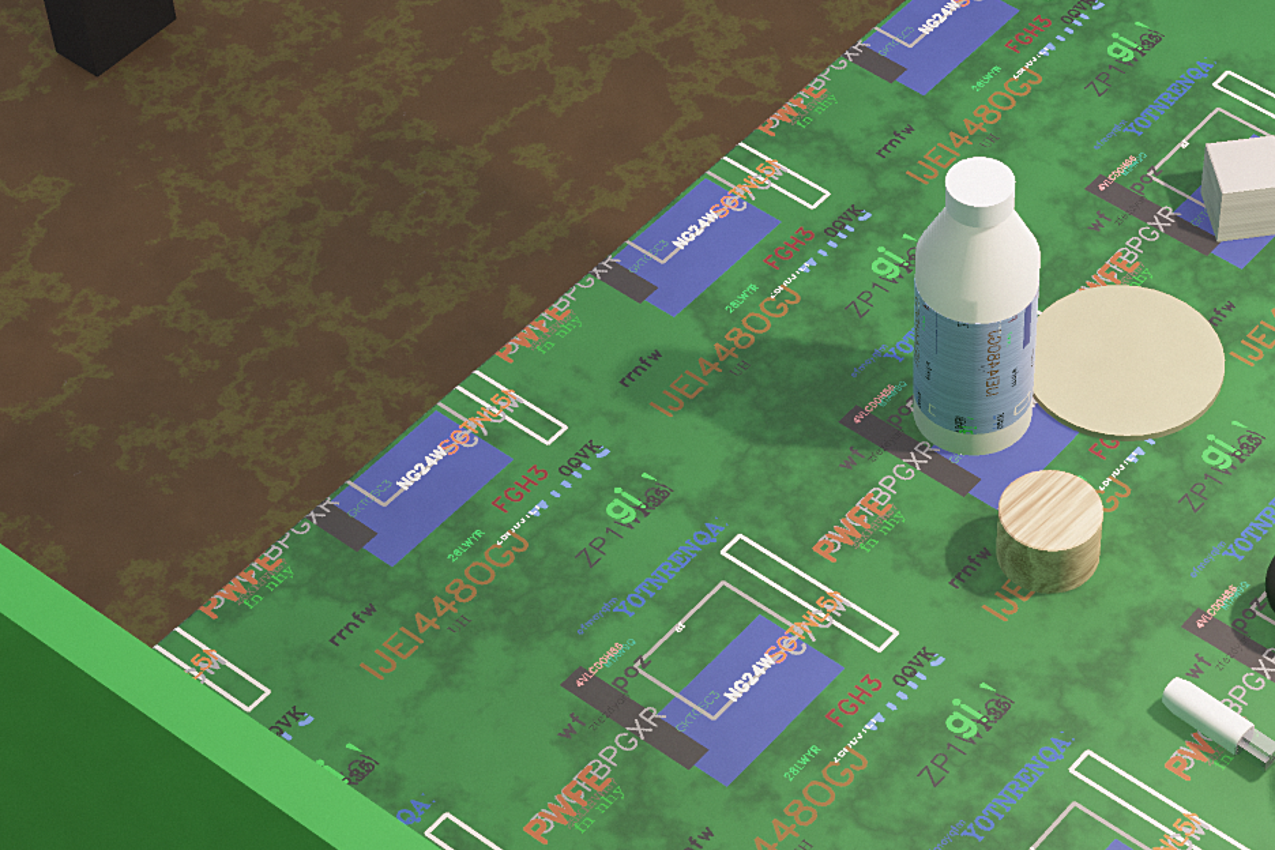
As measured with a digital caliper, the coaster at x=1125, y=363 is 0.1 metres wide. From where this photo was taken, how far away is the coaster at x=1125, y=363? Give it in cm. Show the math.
Real span ~ 10.0 cm (as stated)
Edges: (1036, 358), (1224, 368)
Span in pixels = sqrt((1224 - 1036)**2 + (368 - 358)**2) = 188 px
Focal length ~ 3540 px
Distance = focal length * real span / span in pixels = 3540 * 10.0 / 188 = 188.3 cm
